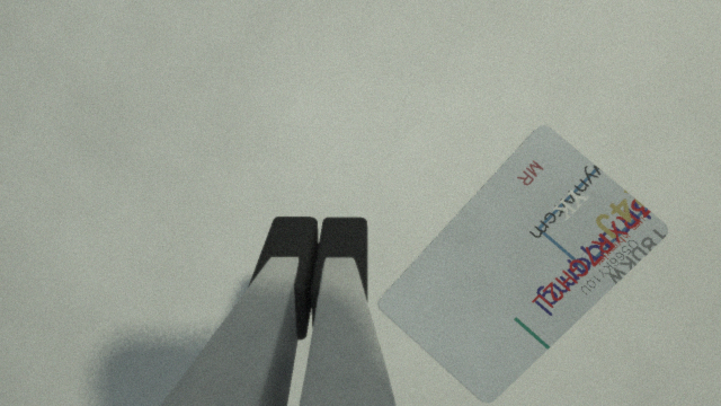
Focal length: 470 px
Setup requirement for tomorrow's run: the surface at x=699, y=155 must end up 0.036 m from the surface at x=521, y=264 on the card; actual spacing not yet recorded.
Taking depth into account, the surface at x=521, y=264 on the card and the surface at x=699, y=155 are 0.065 m apart.
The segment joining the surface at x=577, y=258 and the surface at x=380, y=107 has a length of 0.085 m.
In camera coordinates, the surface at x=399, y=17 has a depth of 0.163 m.
